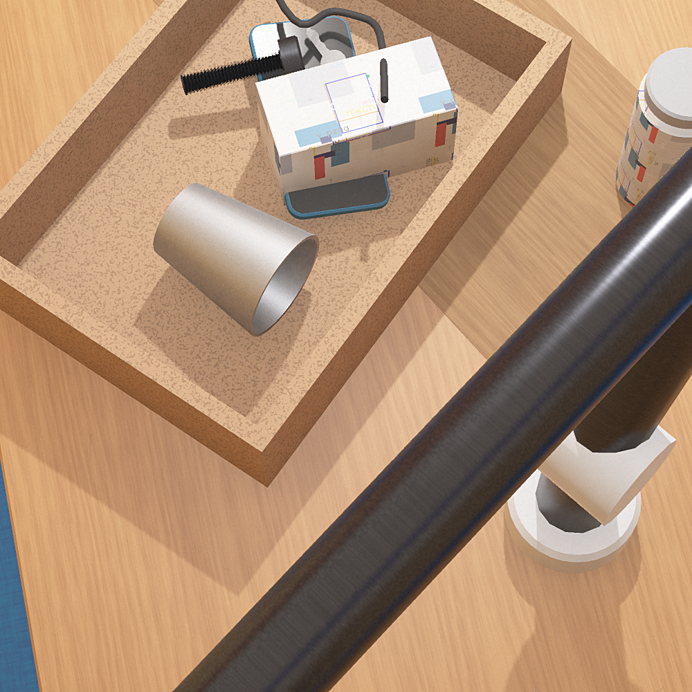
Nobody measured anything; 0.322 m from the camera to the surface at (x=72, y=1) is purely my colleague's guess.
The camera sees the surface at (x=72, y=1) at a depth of 1.371 m.
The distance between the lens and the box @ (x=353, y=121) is 1.237 m.
